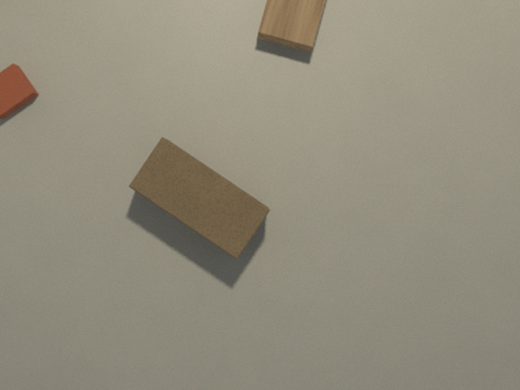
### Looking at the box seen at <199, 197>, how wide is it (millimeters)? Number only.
37

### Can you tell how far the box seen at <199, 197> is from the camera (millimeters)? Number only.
386

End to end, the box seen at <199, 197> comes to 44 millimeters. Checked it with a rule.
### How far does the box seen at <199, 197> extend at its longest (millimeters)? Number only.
44

